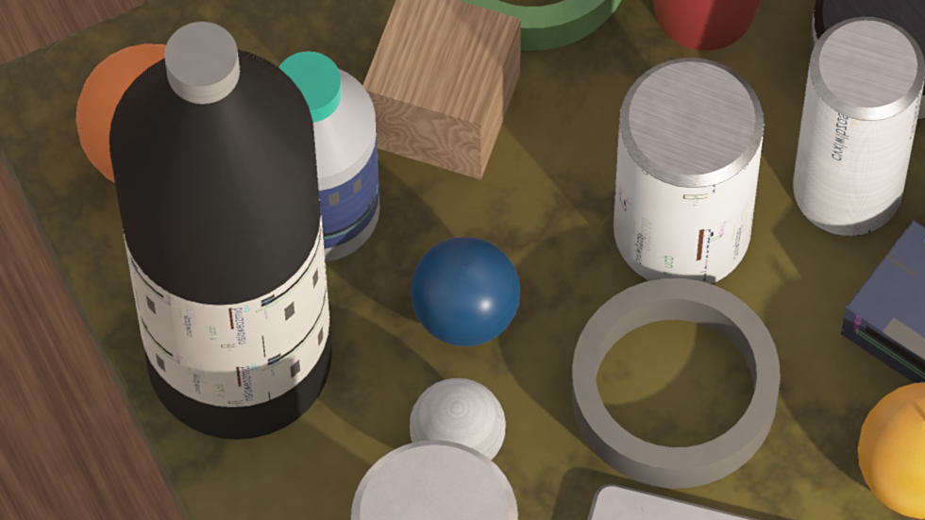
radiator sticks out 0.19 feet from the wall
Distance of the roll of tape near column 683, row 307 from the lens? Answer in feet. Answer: 7.1 feet
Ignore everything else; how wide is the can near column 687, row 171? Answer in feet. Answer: 0.2 feet
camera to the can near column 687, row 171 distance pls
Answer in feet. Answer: 6.8 feet
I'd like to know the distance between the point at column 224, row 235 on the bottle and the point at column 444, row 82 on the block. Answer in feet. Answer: 0.8 feet
